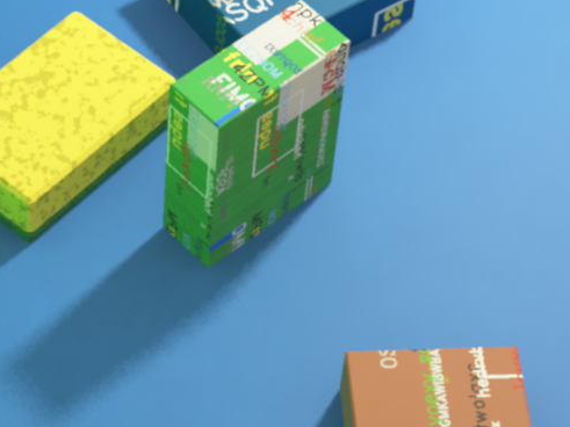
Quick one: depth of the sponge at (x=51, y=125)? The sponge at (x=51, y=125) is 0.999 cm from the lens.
Roughly 0.999 m. The 0.999 cm figure must have the wrong number or unit.
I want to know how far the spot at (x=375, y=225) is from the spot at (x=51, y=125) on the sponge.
Roughly 0.142 m in a straight line.
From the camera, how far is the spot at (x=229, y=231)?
Its depth is about 0.987 m.
